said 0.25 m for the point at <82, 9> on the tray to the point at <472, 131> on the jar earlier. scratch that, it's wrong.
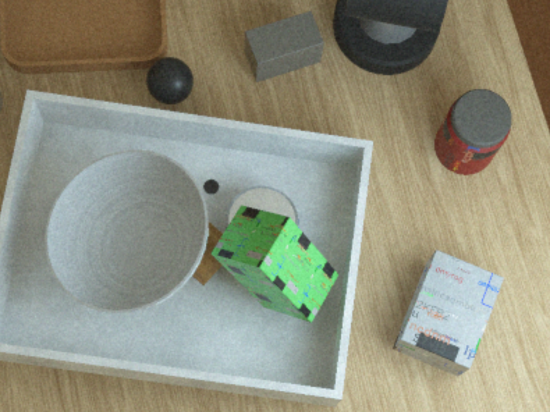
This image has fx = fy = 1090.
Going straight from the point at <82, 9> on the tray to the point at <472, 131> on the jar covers 0.507 m.
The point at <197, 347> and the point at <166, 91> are 0.303 m apart.
